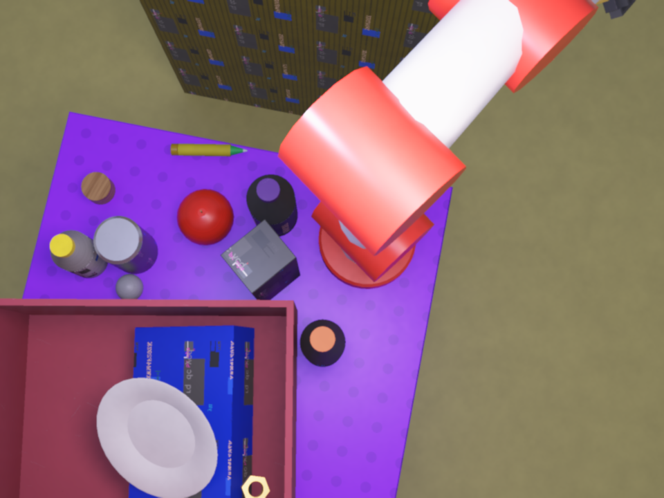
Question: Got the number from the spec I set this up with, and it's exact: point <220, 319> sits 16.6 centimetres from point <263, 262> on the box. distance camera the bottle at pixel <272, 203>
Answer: 89.4 centimetres

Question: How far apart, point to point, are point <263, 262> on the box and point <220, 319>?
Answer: 16.6 centimetres

